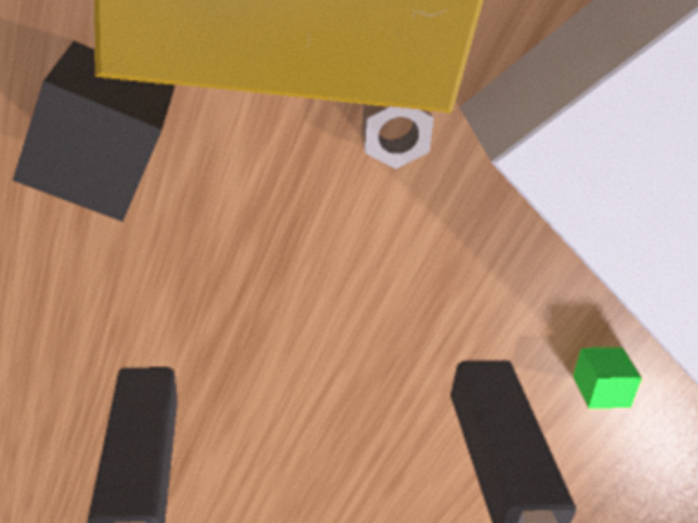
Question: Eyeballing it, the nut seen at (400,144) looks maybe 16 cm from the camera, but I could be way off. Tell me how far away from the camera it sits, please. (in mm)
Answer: 209

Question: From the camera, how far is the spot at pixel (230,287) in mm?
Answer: 241

